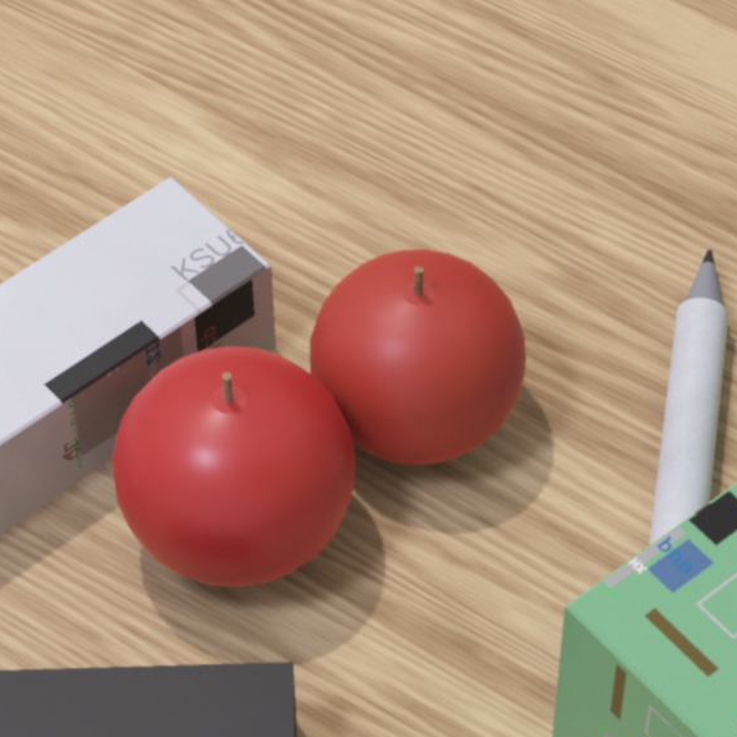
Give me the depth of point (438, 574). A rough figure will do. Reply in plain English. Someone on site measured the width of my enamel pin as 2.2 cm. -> In camera coordinates, point (438, 574) has a depth of 75 cm.
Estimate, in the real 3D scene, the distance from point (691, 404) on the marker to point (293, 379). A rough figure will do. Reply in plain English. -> The segment joining point (691, 404) on the marker and point (293, 379) has a length of 12 cm.
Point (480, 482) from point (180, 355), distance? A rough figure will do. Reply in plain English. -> The distance from point (480, 482) to point (180, 355) is 9 cm.
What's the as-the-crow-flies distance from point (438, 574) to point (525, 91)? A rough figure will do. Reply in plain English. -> In the real scene, point (438, 574) and point (525, 91) are separated by 19 cm, point to point.
